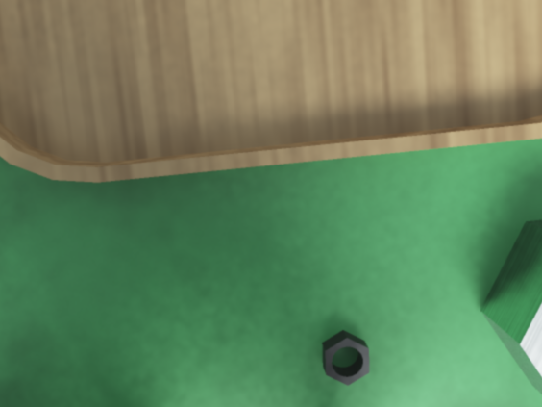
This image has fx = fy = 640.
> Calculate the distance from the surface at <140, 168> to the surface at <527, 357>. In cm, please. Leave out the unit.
8.5
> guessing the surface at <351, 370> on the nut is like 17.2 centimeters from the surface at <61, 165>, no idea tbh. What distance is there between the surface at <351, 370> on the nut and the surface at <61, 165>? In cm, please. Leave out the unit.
7.7
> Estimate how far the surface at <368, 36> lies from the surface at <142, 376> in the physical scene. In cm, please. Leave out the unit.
9
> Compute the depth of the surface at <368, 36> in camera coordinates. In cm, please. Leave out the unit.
13.3
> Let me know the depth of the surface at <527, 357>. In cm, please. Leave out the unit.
13.1
